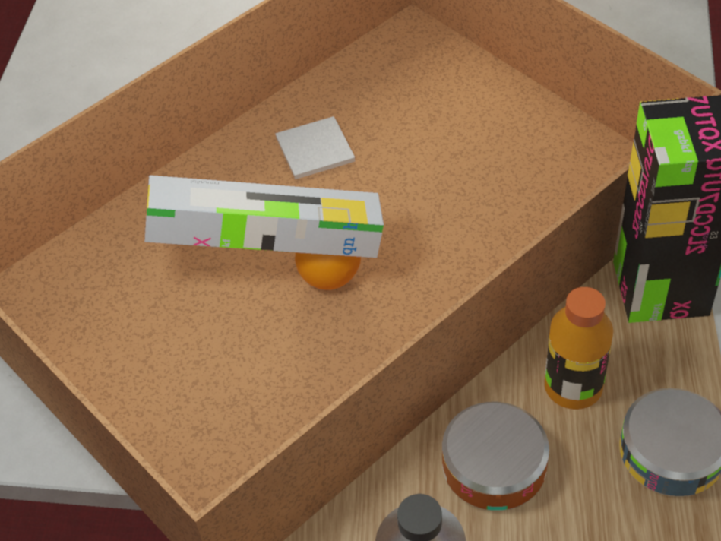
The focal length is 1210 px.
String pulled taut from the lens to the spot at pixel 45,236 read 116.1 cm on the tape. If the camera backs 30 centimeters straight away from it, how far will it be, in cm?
146.1 centimeters
